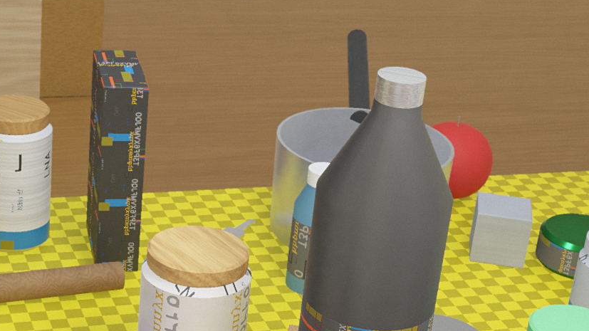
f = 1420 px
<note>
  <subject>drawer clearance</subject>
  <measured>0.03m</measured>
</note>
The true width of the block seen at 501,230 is 0.05m.
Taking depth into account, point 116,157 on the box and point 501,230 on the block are 0.38m apart.
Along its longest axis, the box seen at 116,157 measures 0.19m.
